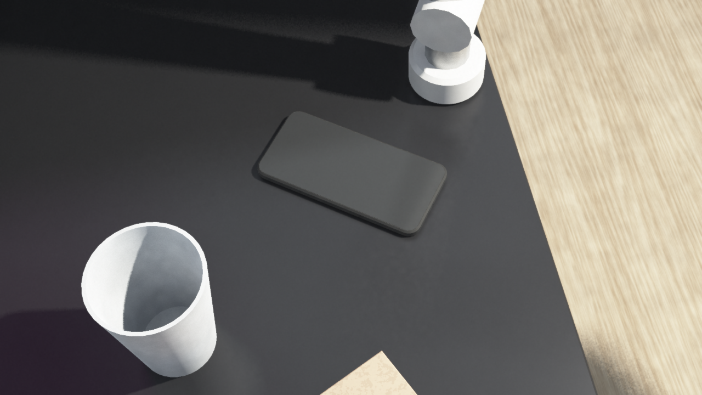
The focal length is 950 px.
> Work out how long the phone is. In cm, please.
Around 15.2 cm
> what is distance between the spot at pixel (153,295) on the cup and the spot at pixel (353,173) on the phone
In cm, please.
Around 19.7 cm
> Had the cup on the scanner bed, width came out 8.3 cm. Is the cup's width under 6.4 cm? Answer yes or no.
No
